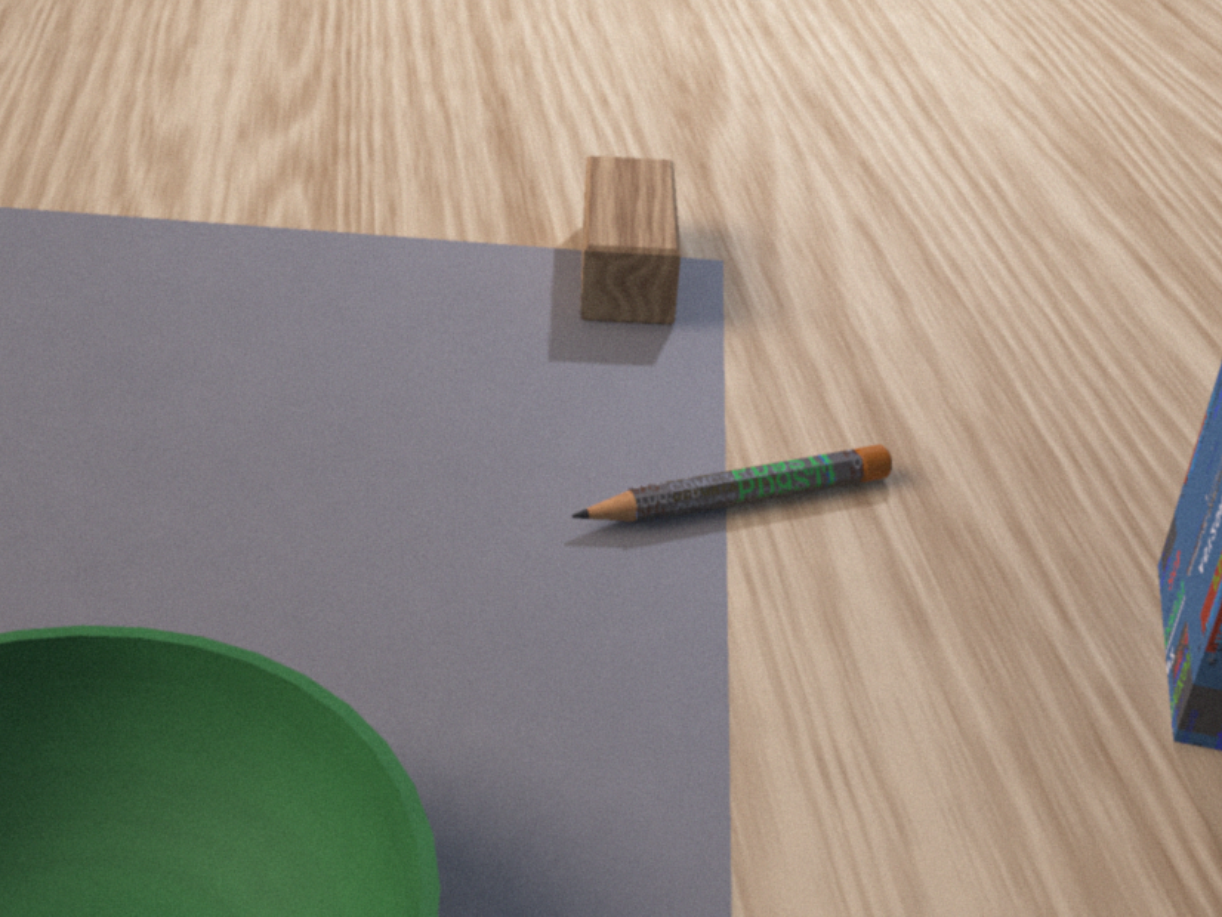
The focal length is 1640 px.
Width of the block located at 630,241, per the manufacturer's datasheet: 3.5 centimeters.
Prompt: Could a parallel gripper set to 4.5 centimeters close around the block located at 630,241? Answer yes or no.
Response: yes

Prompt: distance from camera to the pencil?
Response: 51.2 centimeters

